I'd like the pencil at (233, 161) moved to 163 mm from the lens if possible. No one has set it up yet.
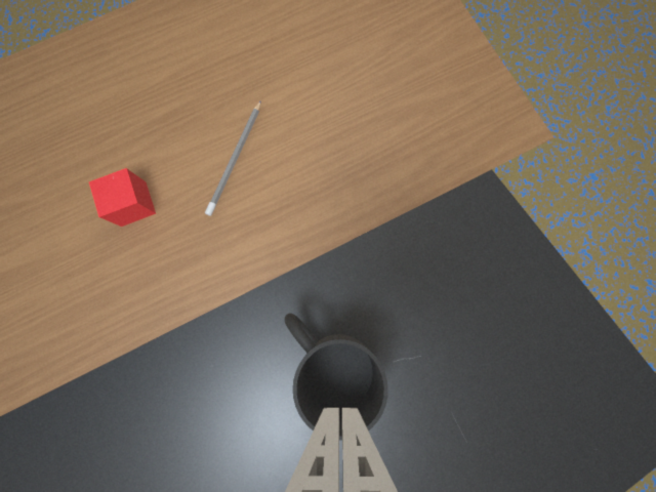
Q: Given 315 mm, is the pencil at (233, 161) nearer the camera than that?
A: No.
